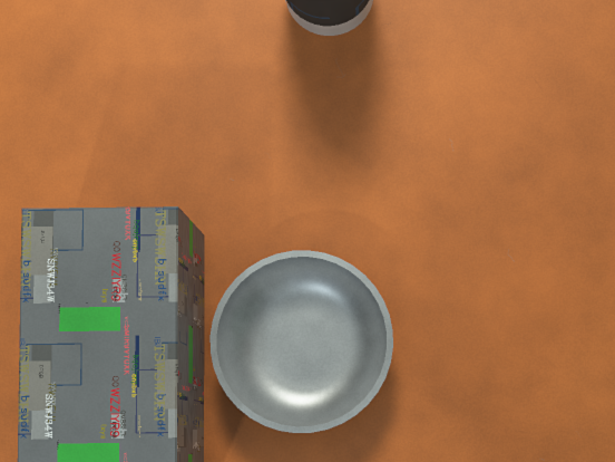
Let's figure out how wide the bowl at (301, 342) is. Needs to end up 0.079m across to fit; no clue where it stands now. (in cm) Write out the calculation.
Distance from the camera ≈ 60.2 cm
Edges: (211, 341), (392, 341)
Apparent size = 392 − 211 = 181 px
Focal length ≈ 1290 px
Physical size = distance from the camera × apparent size ÷ focal length = 60.2 × 181 ÷ 1290 = 8.4 cm
